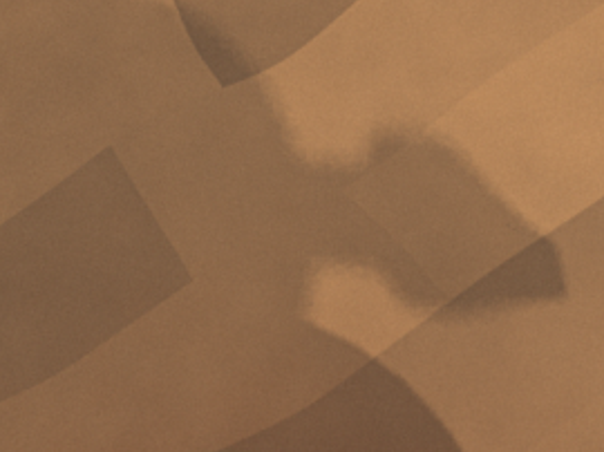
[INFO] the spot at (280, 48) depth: 27.9 cm
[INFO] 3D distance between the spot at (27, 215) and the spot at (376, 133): 9.1 cm
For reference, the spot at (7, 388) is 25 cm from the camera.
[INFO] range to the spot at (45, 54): 29.6 cm
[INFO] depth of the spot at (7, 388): 25 cm
